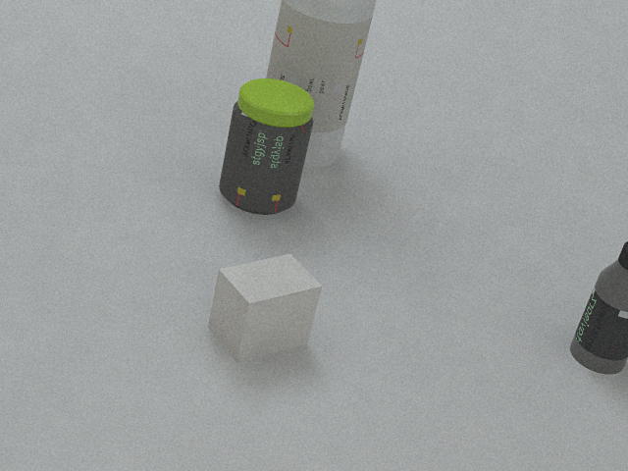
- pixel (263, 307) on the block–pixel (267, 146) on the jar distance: 20.2 cm
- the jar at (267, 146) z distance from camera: 99 cm
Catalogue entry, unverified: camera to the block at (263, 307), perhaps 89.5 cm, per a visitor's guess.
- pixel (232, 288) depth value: 84.1 cm
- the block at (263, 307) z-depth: 83.6 cm
